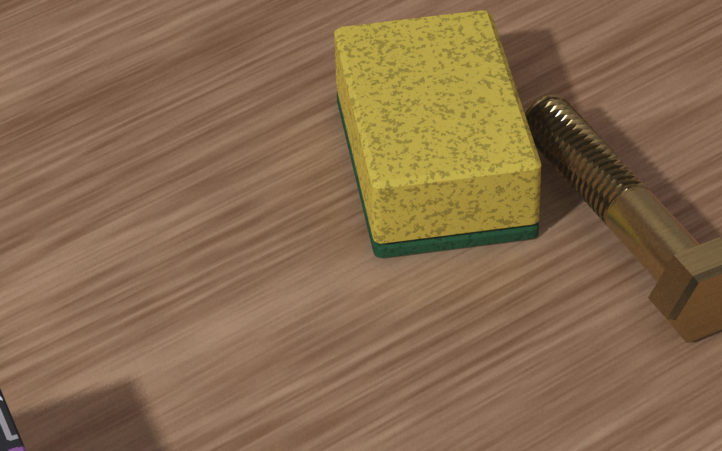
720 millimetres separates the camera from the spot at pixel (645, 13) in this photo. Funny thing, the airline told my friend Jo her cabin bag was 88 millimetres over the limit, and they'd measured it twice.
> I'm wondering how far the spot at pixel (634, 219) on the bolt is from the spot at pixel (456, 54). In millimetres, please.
75 mm
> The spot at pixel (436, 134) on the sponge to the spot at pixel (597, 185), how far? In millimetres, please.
45 mm
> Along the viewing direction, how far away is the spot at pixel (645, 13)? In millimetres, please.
720 mm
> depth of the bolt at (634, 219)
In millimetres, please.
626 mm
